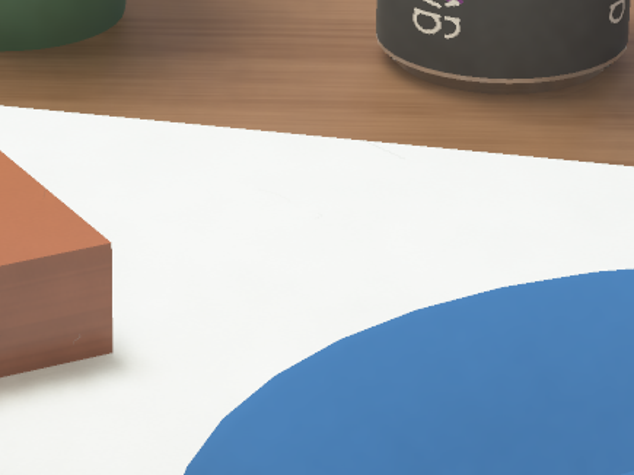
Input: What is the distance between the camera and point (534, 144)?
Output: 73.6 cm
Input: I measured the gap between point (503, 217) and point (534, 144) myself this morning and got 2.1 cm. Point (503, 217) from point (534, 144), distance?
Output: 2.1 cm
